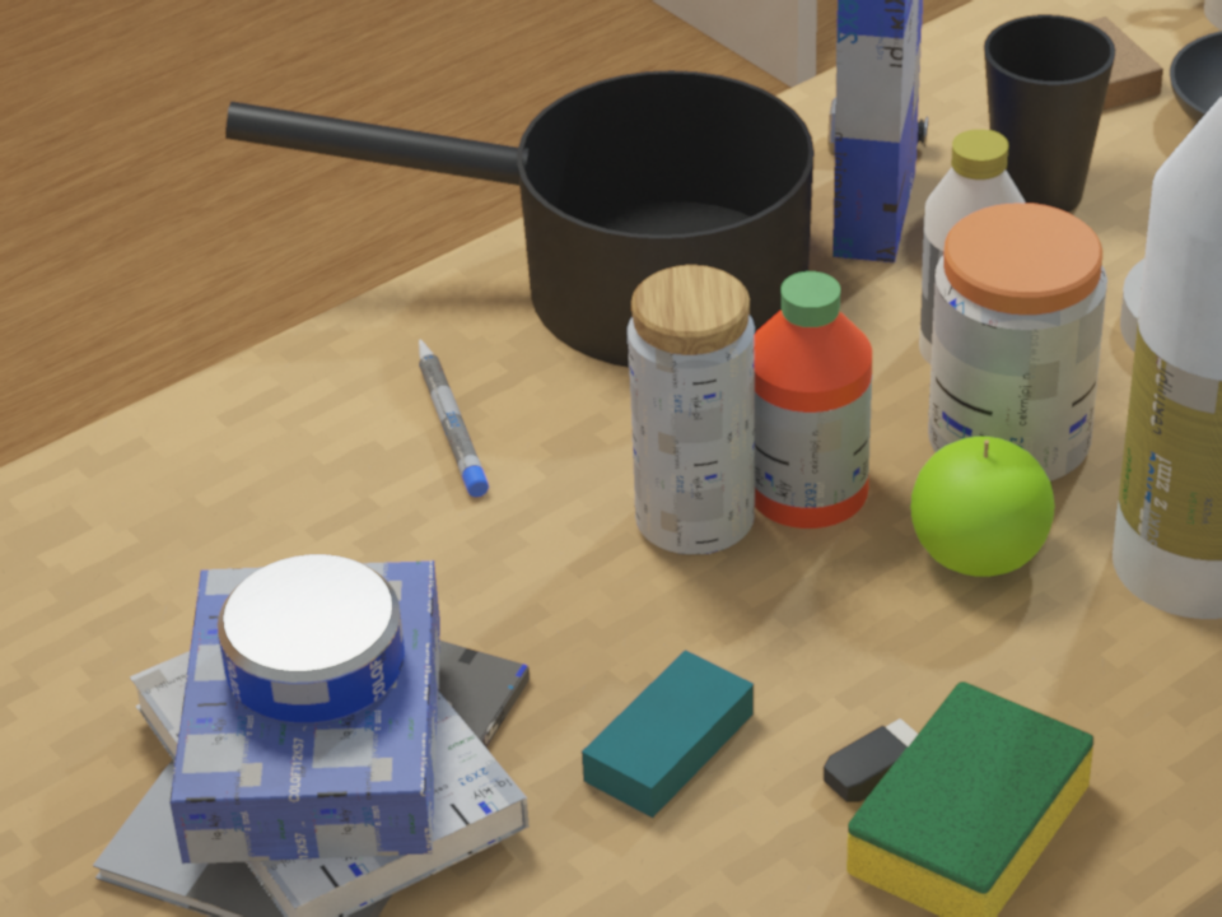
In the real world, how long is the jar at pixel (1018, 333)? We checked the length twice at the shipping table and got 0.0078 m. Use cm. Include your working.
0.0078 m can't be right, so I'll go by the picture.
Depth ≈ 147.3 cm
Edge pixels: (1005, 440), (1029, 204)
Span in pixels = √((1029 - 1005)² + (440 - 204)²) = 237 px
Focal length ≈ 2790 px
True span = depth · span in pixels / focal length = 147.3 · 237 / 2790 = 12.5 cm
